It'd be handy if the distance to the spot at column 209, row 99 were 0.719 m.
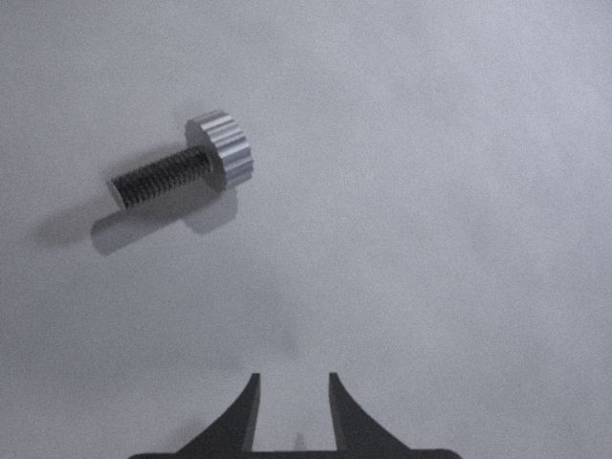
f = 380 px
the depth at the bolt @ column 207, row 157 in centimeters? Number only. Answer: 17.9
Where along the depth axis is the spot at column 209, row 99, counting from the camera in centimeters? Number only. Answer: 21.9
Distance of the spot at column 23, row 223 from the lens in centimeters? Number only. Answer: 16.5
